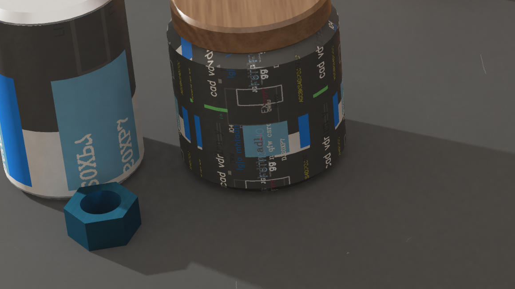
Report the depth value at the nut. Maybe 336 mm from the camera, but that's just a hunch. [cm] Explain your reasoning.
Real span ~ 3.7 cm
Edges: (66, 222), (139, 210)
Span in the image = sqrt((139 - 66)**2 + (222 - 210)**2) = 74 px
Focal length ~ 1810 px
Depth = focal length * real span / span in the image = 1810 * 3.7 / 74 = 90.5 cm
